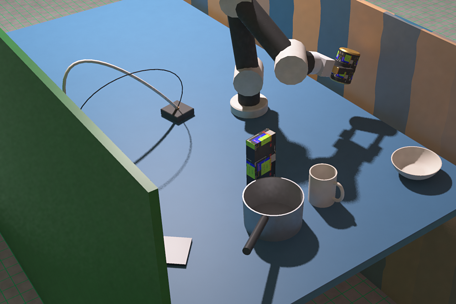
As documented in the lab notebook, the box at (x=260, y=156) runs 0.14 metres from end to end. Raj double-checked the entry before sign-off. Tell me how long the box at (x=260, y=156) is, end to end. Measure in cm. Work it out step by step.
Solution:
True size = 14.0 cm (from the question)
No estimate is needed, so the answer is 14.0 cm.
